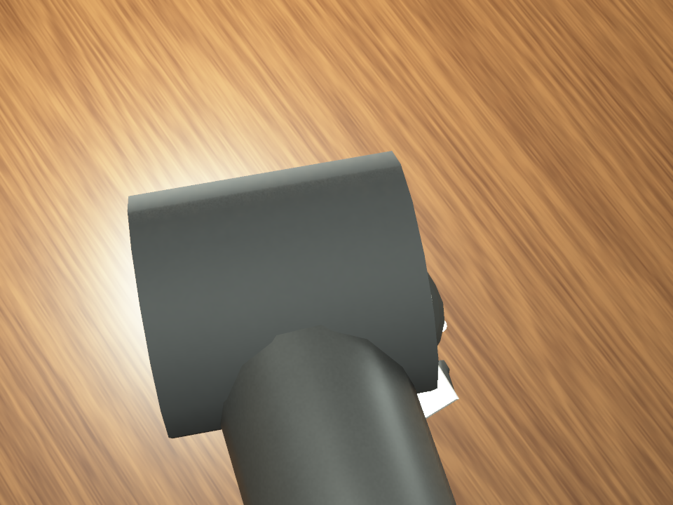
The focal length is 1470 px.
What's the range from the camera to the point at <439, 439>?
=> 35.5 in
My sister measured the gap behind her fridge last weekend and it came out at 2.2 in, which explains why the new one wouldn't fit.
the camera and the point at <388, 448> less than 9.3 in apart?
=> No
